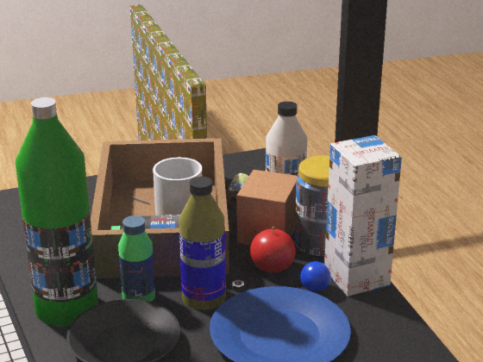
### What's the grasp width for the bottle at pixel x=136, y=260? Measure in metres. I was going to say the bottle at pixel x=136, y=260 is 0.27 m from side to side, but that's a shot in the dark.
0.05 m

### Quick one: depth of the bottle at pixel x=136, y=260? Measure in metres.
1.28 m

